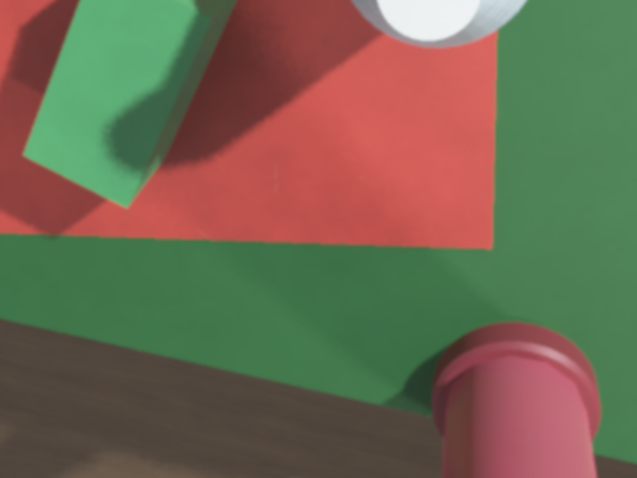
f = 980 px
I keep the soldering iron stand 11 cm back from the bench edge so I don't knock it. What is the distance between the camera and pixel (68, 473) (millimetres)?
1500 mm.
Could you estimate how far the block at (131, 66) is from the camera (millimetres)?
439 mm.
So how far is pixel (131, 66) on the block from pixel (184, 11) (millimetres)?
38 mm.
